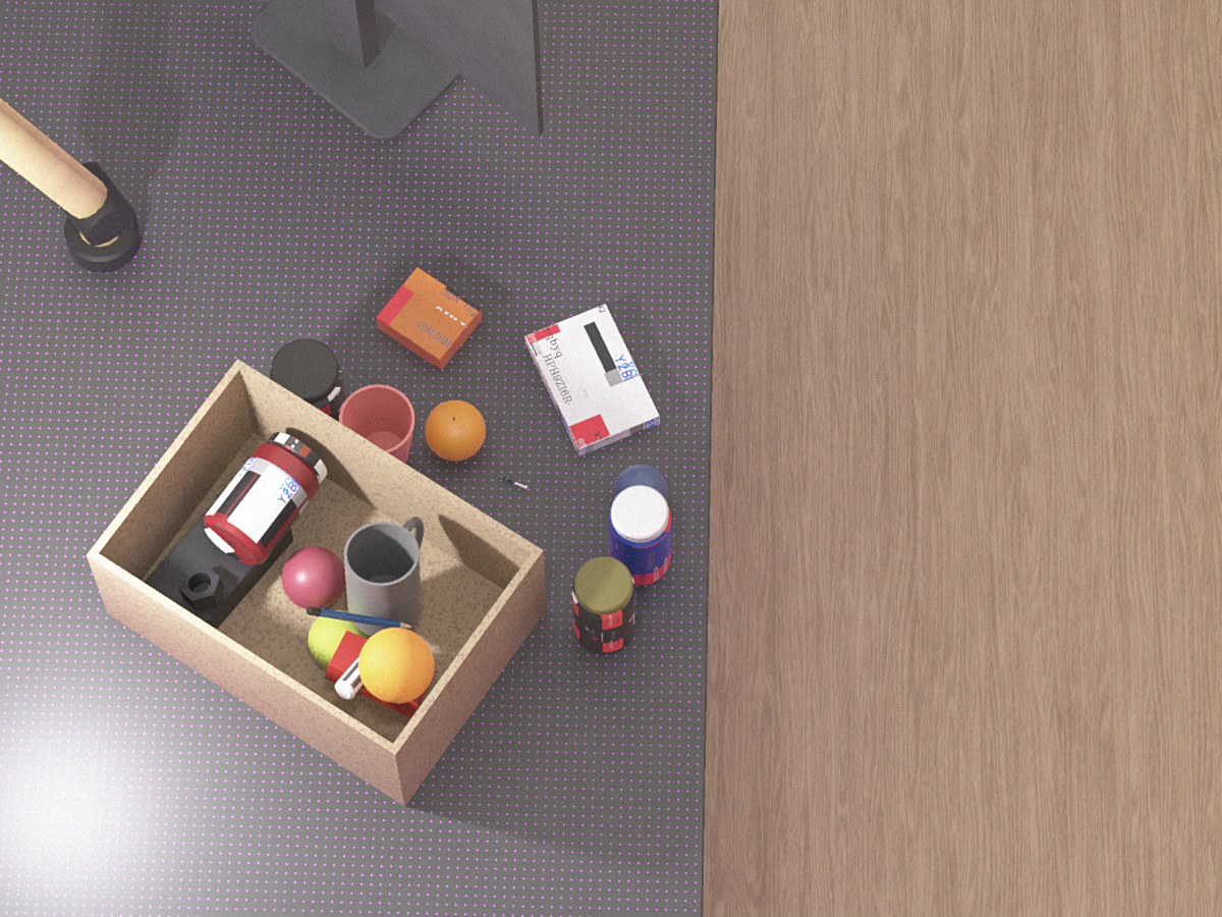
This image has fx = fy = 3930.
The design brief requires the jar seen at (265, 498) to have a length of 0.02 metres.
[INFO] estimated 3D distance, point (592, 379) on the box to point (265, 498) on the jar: 0.39 metres
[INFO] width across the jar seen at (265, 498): 0.08 metres
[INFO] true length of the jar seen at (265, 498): 0.14 metres
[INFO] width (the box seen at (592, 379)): 0.1 metres
